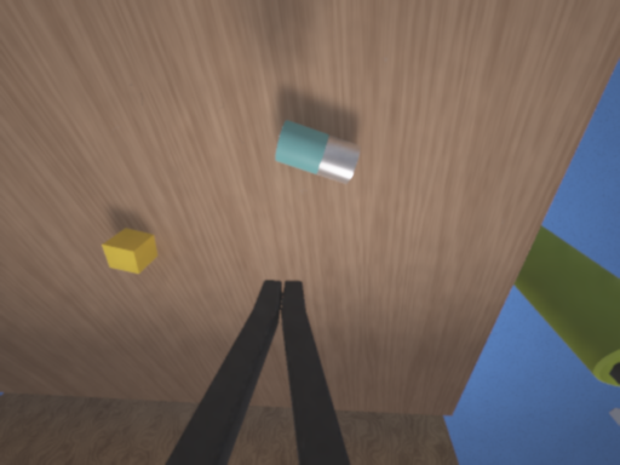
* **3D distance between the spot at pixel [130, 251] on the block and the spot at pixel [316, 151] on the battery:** 18cm
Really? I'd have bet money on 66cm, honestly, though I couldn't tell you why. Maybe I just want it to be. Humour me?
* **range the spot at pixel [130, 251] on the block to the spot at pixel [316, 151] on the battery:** 18cm
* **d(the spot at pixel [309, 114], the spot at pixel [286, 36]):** 4cm
